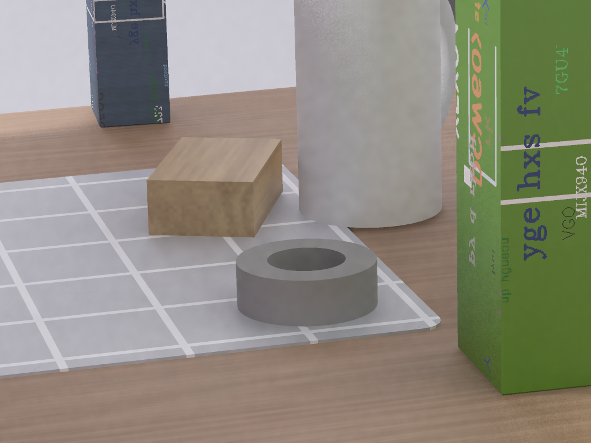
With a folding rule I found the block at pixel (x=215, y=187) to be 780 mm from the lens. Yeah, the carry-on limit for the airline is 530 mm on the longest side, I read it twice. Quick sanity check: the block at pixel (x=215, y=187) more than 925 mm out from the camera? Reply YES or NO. NO
